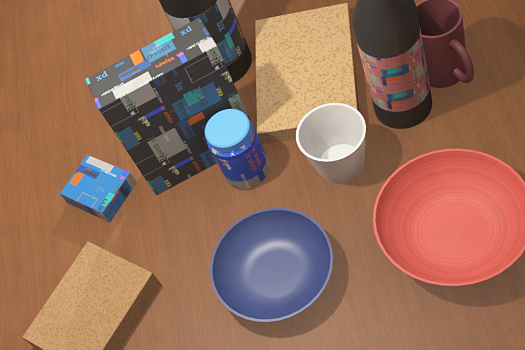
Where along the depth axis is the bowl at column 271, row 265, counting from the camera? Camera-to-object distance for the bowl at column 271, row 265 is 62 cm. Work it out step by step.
Distance from the camera ≈ 62.0 cm (given)
So the depth is 62.0 cm.
